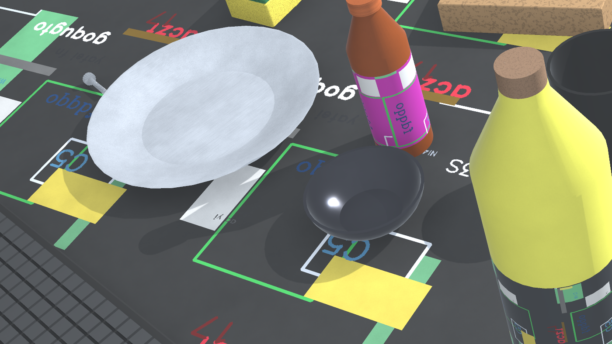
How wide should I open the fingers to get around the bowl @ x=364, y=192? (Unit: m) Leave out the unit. 0.111
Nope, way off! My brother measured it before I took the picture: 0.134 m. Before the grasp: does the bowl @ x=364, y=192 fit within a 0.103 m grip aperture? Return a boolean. False
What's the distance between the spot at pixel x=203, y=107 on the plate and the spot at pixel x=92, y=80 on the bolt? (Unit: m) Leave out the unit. 0.195
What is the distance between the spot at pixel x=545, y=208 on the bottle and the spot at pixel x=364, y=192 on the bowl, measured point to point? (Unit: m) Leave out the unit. 0.483
